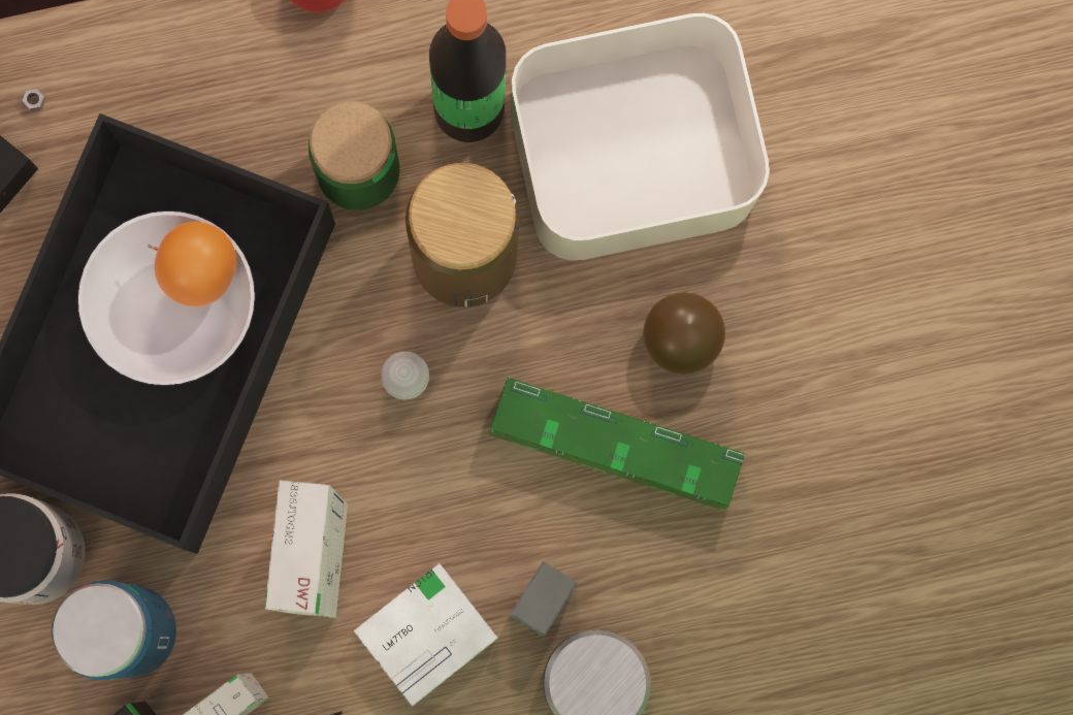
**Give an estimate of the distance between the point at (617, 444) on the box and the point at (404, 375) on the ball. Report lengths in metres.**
0.2 m

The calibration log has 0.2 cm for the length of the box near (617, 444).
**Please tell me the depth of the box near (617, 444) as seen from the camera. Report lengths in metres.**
1.4 m

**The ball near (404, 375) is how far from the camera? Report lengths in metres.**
1.5 m

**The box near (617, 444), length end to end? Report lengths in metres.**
That 0.2 cm doesn't fit this picture. I'd estimate 0.2 m.

